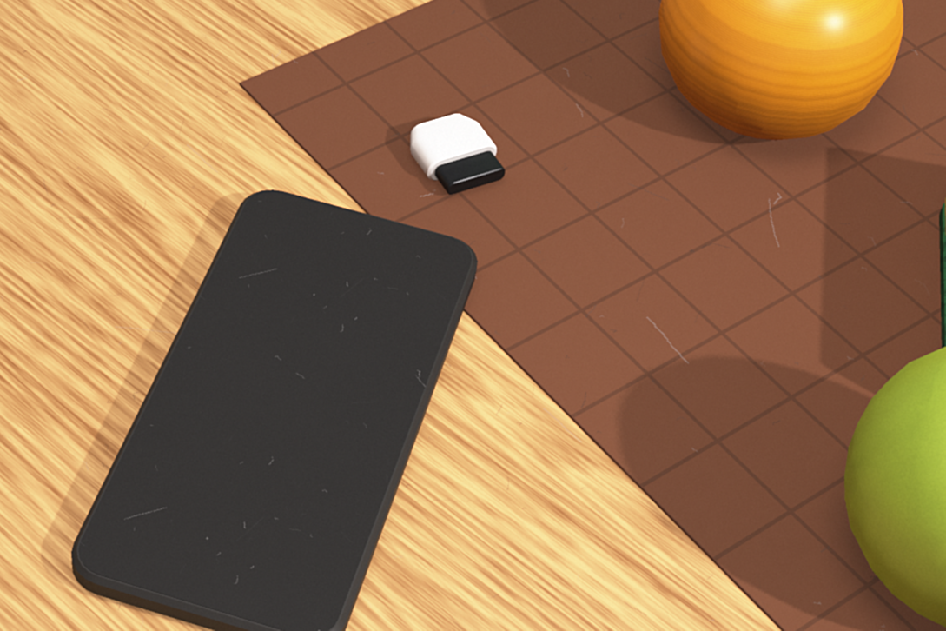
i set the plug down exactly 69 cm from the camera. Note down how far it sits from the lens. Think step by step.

Depth ≈ 69.0 cm, as given
There's nothing to calculate: the depth is 69.0 cm.
